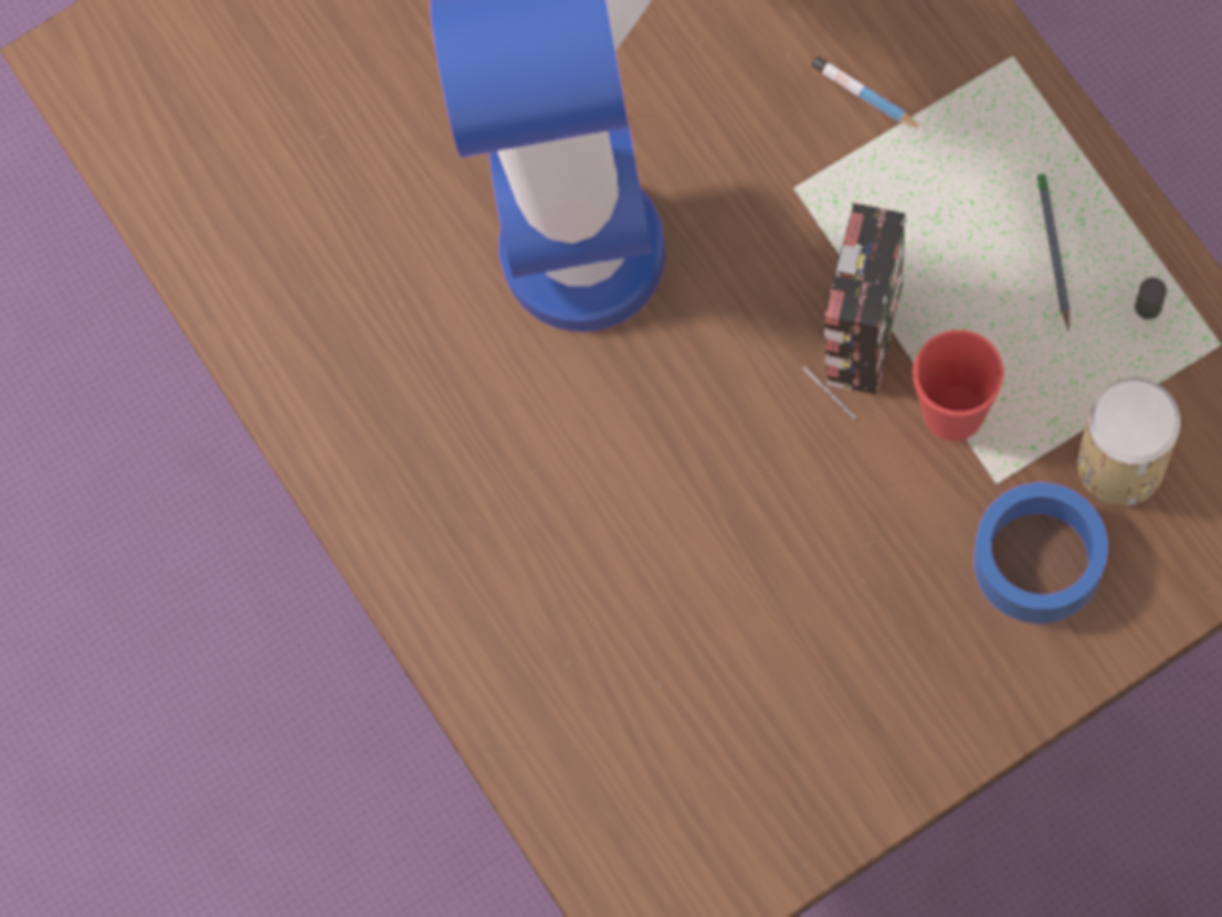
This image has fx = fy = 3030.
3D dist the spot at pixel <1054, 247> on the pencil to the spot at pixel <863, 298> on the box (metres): 0.24
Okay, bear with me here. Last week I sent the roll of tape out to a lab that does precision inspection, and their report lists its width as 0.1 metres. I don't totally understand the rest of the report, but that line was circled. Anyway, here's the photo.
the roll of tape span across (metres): 0.1
